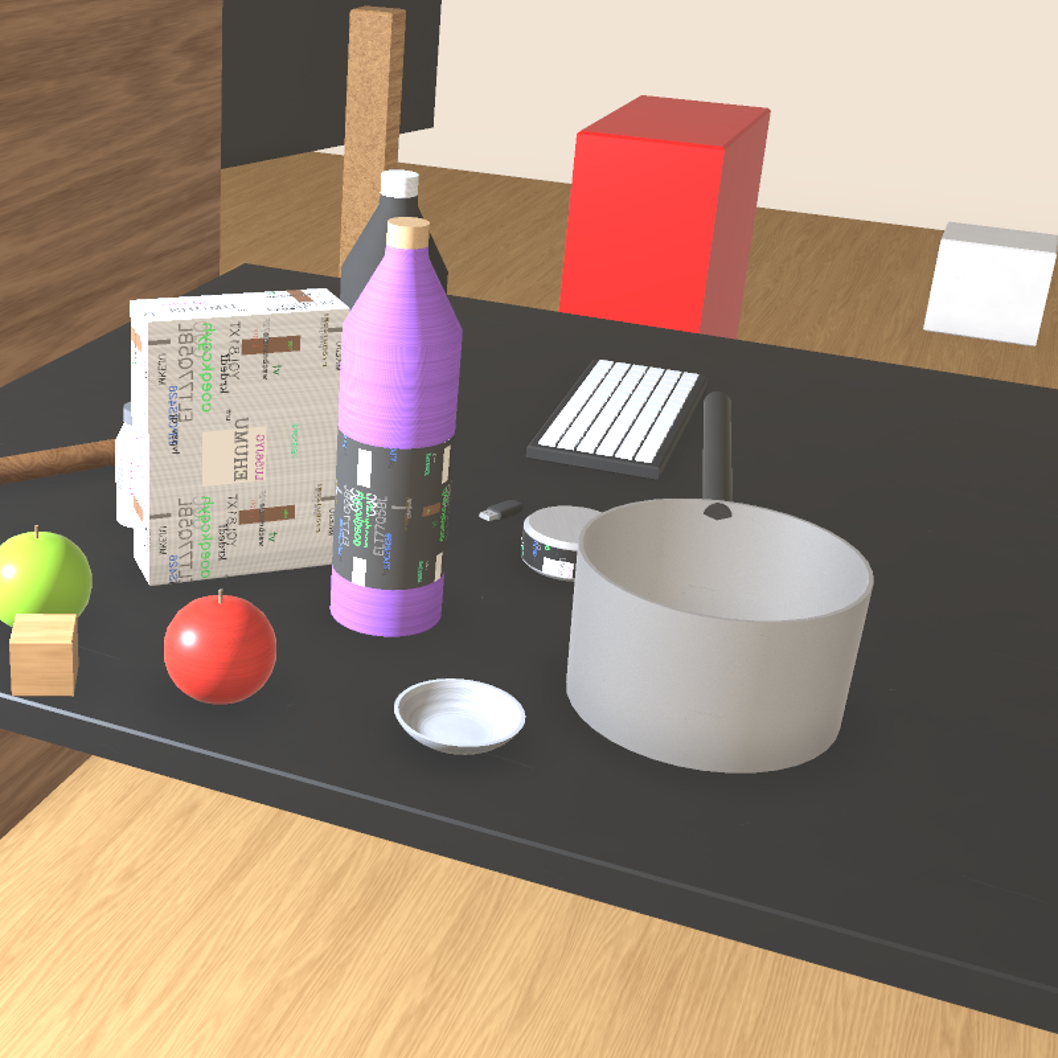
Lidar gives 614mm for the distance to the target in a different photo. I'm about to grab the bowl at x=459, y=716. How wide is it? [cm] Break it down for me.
Depth ≈ 110.3 cm
Opposite edges: (397, 716), (524, 716)
Span in the image = 524 − 397 = 127 px
Focal length ≈ 1610 px
Real span = depth × span in the image ÷ focal length = 110.3 × 127 ÷ 1610 = 8.7 cm
